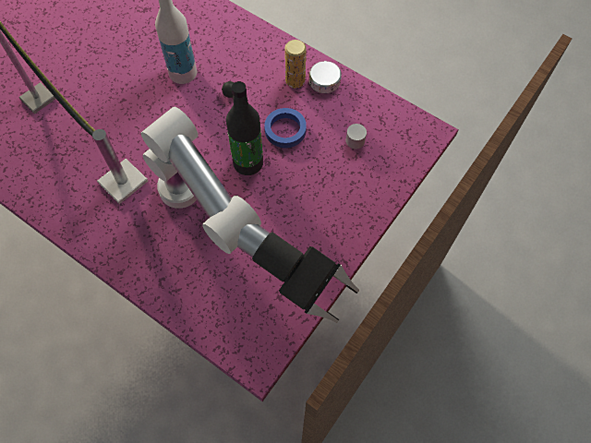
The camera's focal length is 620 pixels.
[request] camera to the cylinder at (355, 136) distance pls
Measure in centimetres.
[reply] 155 centimetres
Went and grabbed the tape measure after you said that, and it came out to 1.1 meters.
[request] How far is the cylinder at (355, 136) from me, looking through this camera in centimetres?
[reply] 110 centimetres
